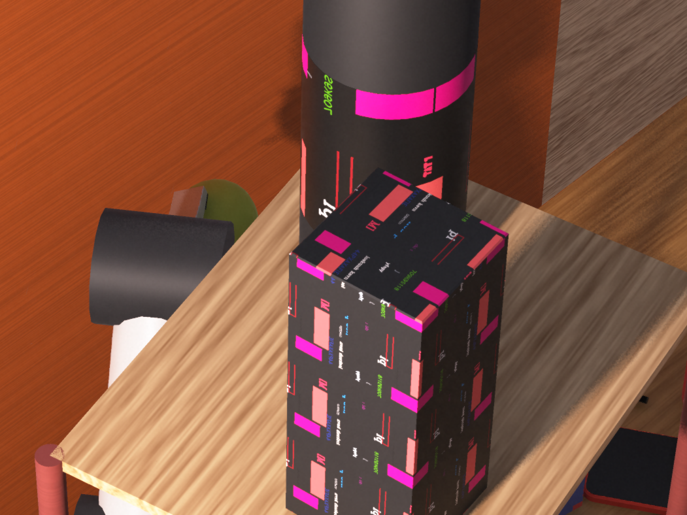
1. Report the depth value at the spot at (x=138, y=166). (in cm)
About 247 cm.
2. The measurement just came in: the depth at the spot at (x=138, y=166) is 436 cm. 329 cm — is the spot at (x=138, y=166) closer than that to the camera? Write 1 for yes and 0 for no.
0
